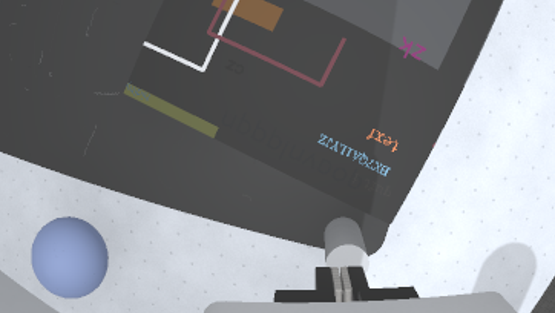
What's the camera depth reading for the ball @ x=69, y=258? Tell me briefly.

Close to 14.8cm.

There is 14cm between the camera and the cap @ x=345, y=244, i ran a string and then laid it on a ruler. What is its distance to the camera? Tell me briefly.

That's 14cm.

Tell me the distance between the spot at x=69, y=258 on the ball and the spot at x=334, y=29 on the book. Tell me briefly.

Straight line: 15.1cm.

